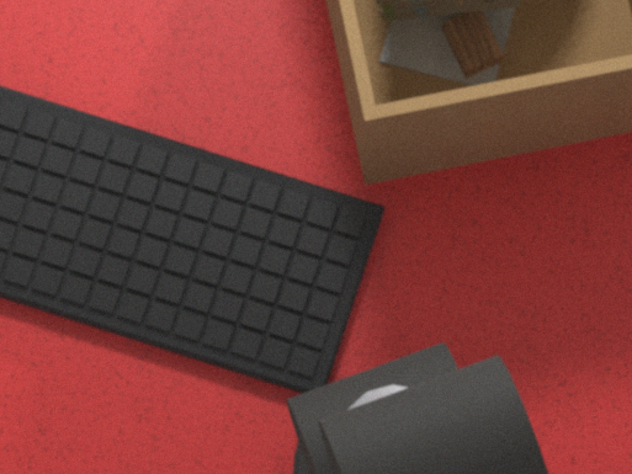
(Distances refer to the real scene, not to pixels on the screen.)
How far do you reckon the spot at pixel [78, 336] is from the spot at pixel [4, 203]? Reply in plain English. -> Roughly 0.1m in a straight line.
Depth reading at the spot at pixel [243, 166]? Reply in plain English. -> 2.5m or so.
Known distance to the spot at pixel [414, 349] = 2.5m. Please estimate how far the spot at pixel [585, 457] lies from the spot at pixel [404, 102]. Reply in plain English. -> Straight line: 0.3m.
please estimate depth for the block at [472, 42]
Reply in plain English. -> That's 2.5m.
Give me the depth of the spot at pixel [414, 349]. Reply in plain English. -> The camera is 2.5m from the spot at pixel [414, 349].
